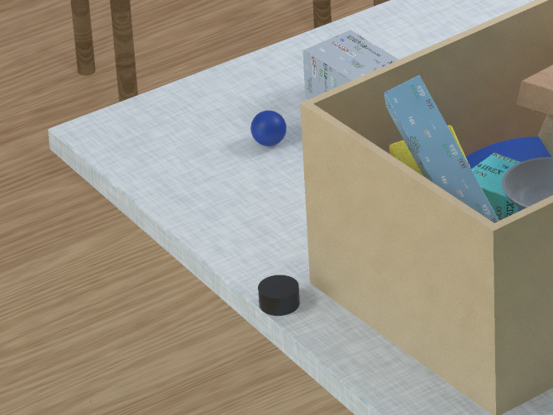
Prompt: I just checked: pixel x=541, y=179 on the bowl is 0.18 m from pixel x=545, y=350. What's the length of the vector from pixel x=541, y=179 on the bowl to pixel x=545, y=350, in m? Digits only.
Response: 0.18

